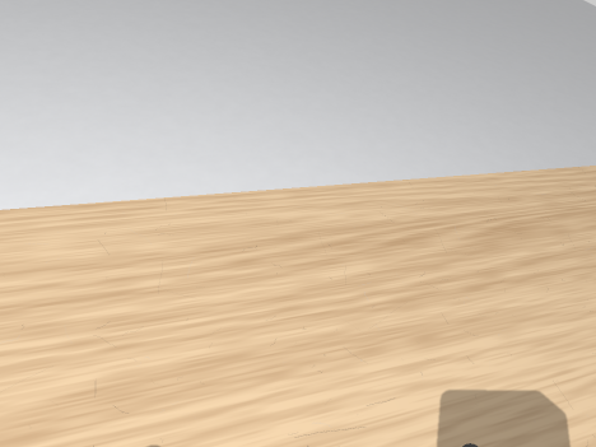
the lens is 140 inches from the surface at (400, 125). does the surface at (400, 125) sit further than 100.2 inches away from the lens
yes
